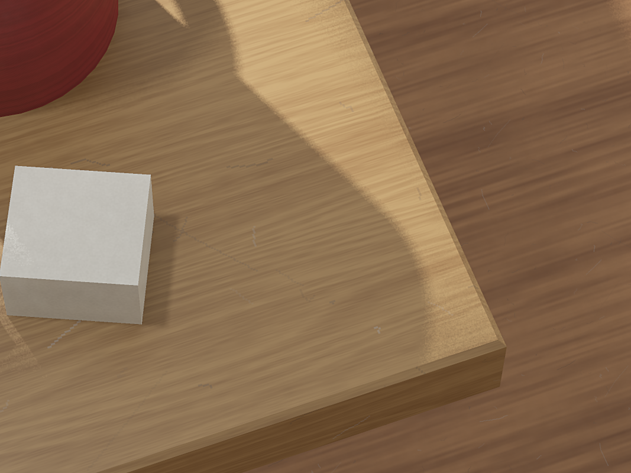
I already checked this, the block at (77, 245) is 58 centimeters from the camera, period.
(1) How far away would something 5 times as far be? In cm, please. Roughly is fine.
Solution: Going by the figure you gave, it's 290 centimeters.
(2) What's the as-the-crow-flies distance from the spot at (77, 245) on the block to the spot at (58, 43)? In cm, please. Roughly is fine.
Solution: Straight line: 5 centimeters.
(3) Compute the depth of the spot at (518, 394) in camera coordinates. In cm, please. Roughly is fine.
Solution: 116 centimeters from the camera.
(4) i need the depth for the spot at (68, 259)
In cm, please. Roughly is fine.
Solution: It's 58 centimeters away.
